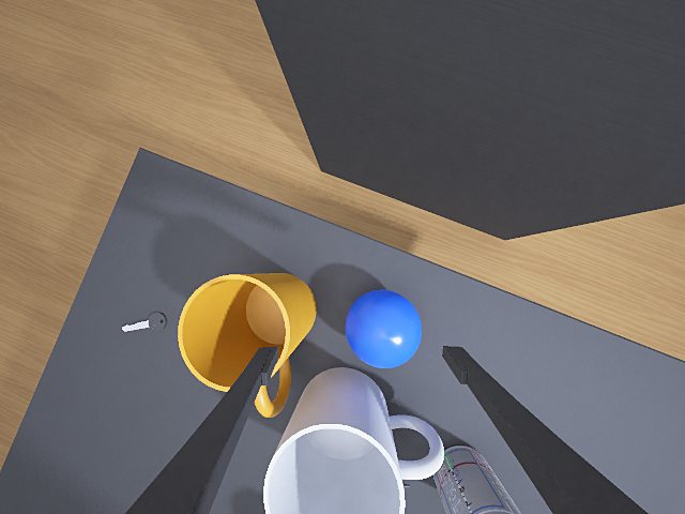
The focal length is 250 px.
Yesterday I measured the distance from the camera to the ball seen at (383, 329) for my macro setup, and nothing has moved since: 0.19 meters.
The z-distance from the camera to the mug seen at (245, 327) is 0.251 meters.
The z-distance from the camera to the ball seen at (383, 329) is 0.19 meters.
